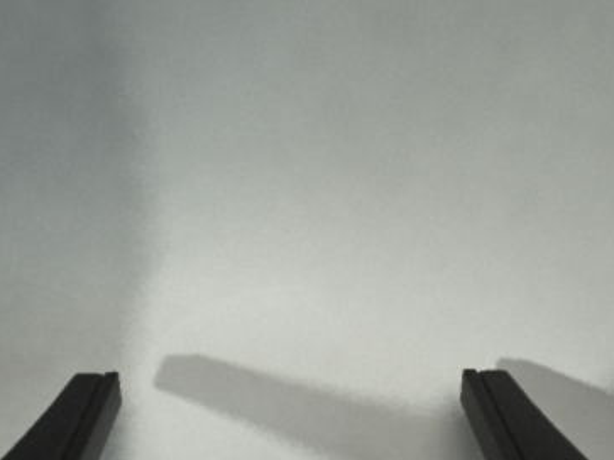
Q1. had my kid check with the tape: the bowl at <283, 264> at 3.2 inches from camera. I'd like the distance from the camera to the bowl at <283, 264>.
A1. It's 3.2 inches.

